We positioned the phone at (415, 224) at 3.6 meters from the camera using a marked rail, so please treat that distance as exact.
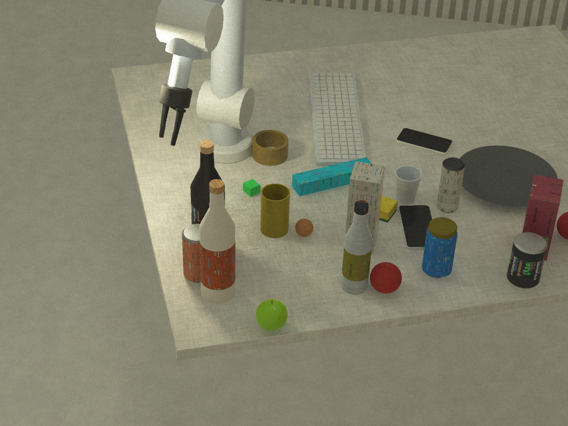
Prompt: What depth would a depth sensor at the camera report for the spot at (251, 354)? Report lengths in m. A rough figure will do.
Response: 4.8 meters

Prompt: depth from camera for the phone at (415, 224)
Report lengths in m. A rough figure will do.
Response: 3.6 meters

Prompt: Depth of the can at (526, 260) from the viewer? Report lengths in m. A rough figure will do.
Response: 3.3 meters

